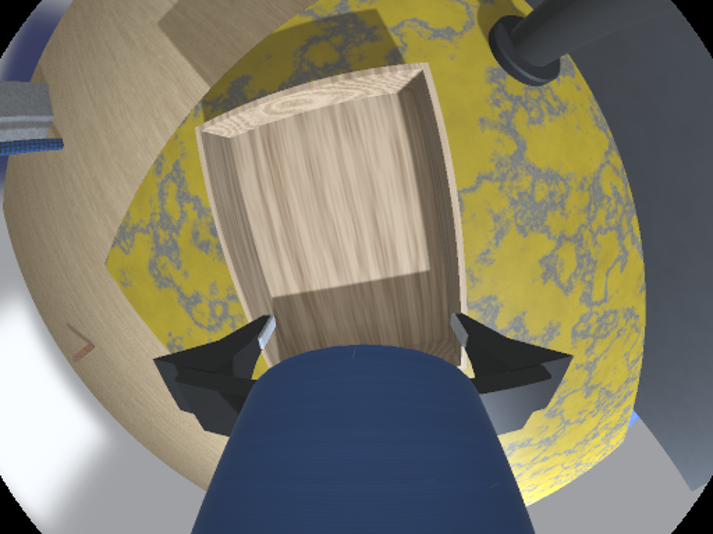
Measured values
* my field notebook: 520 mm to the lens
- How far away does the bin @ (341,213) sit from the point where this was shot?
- about 244 mm
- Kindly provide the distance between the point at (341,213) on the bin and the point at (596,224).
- about 329 mm
